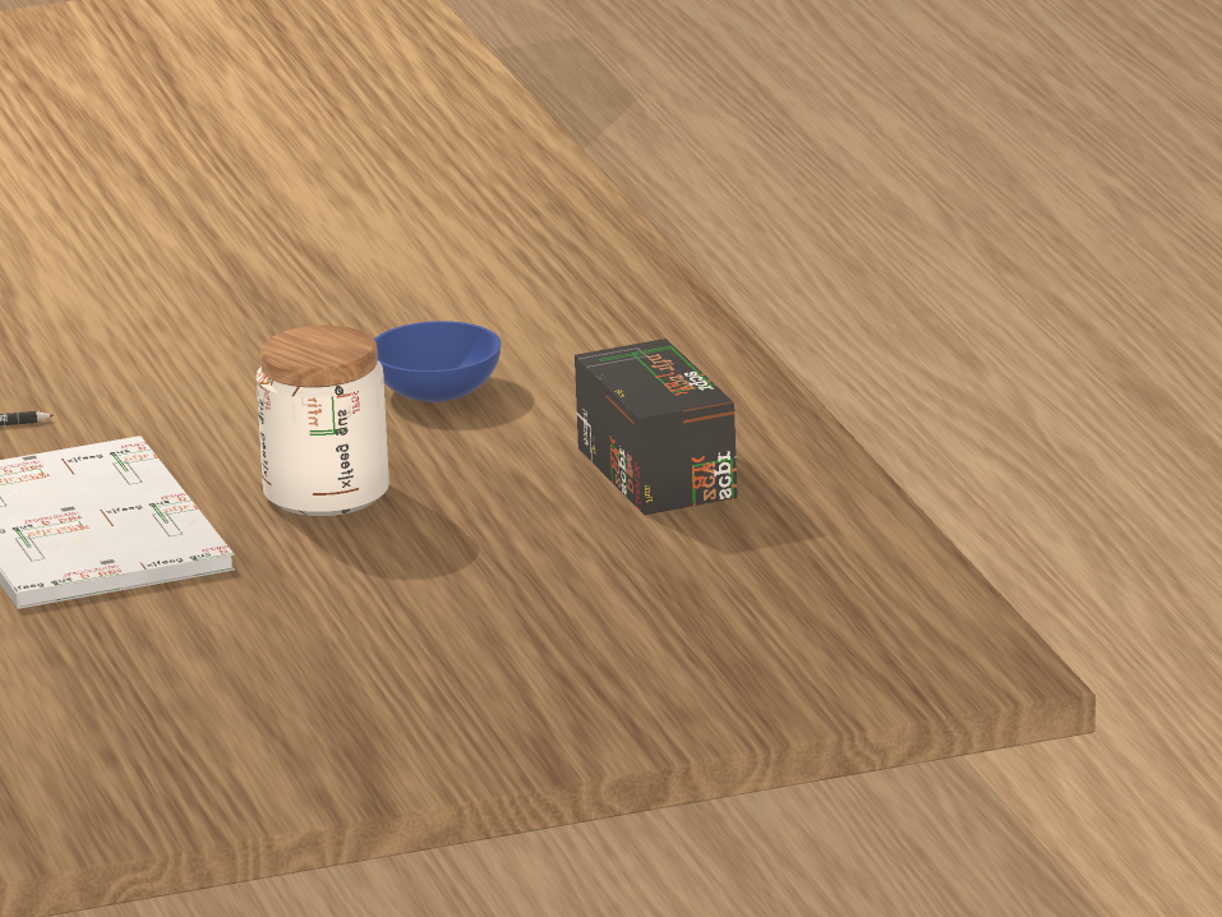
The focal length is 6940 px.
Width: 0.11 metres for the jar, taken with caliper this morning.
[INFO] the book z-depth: 6.09 metres
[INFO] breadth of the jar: 0.11 metres
